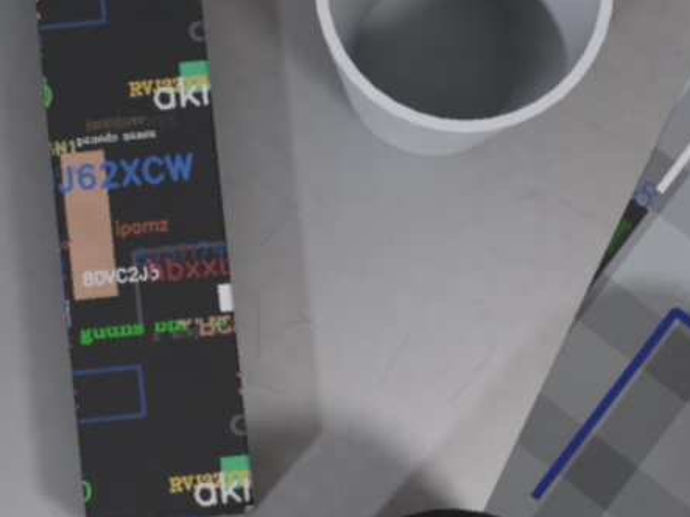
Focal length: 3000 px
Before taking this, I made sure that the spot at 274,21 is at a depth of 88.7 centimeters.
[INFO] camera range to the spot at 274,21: 88.7 centimeters
